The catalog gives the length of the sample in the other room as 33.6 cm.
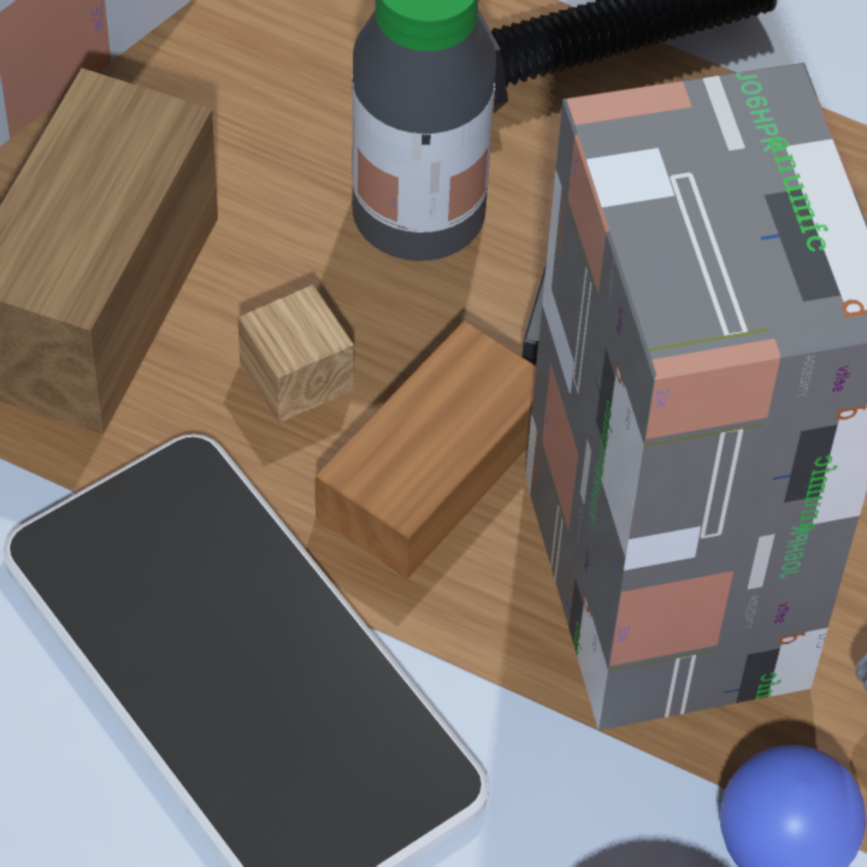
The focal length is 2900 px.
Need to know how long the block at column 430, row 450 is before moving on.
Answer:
The true length of the block at column 430, row 450, not its pixel size, is 7.5 cm.
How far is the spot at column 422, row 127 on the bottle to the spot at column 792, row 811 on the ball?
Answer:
Going straight from the spot at column 422, row 127 on the bottle to the spot at column 792, row 811 on the ball covers 23.4 cm.
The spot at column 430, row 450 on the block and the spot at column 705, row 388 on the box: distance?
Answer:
A string stretched from the spot at column 430, row 450 on the block to the spot at column 705, row 388 on the box would measure 17.5 cm.
